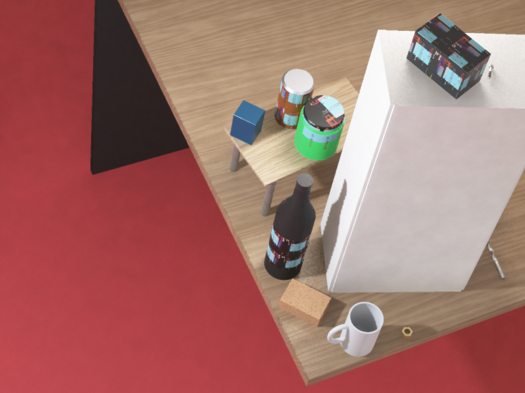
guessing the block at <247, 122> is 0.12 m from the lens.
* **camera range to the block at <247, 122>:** 2.51 m.
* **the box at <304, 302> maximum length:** 0.09 m.
